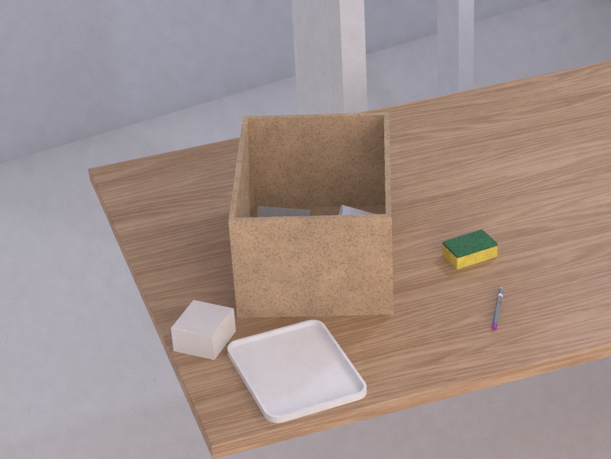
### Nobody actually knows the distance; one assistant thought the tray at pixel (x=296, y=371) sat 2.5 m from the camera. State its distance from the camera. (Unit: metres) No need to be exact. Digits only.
2.8

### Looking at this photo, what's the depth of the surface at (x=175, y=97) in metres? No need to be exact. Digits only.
5.5

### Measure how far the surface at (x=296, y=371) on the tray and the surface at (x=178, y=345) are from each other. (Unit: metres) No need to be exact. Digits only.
0.2

